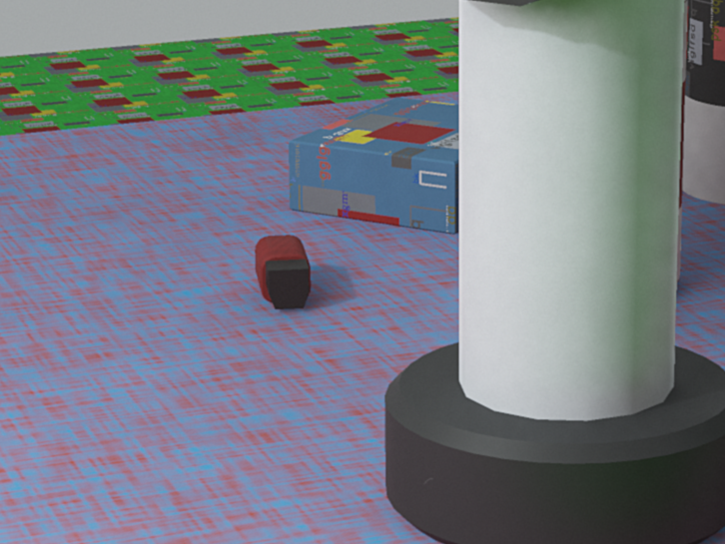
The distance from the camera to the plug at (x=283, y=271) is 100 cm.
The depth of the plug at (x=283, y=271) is 100 cm.
